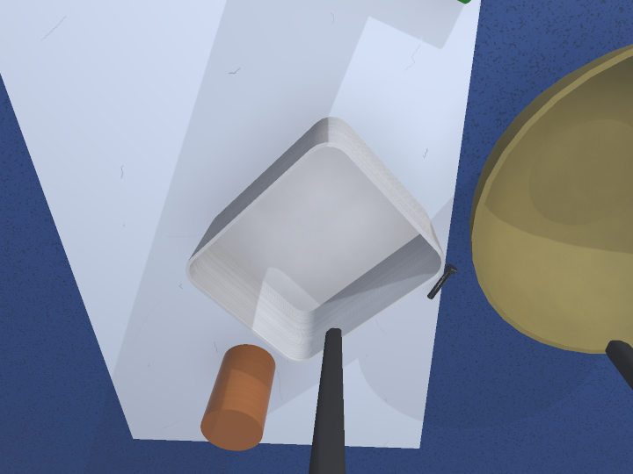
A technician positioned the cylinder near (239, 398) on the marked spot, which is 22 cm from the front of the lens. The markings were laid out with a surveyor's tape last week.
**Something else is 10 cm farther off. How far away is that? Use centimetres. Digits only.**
32

